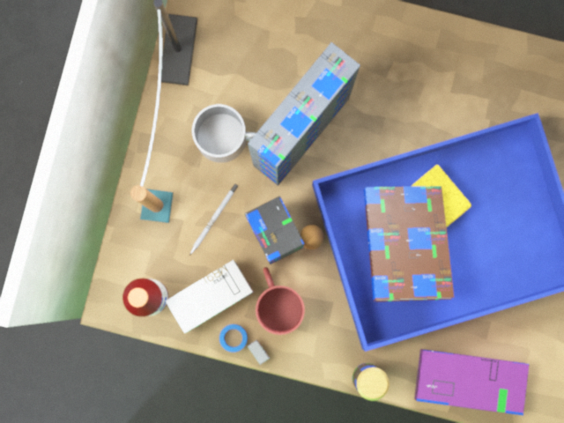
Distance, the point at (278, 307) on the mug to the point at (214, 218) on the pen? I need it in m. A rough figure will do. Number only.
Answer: 0.2
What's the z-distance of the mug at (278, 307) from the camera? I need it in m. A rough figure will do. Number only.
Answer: 2
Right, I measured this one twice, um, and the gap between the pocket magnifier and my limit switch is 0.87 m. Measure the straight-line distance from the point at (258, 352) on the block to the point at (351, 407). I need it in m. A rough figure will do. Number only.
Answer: 0.9
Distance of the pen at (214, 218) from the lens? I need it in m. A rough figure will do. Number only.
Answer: 2
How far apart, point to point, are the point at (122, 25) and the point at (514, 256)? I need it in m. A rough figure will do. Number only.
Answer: 0.8
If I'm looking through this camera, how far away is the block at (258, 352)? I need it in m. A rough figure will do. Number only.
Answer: 1.9
